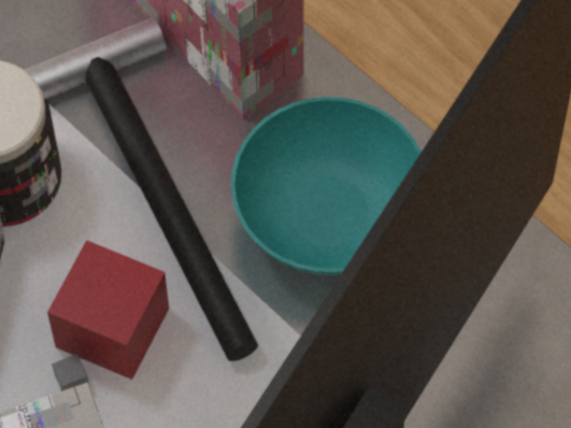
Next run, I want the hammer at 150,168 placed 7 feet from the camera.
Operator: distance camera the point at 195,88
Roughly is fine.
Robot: 6 feet
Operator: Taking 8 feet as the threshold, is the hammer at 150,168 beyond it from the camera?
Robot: no
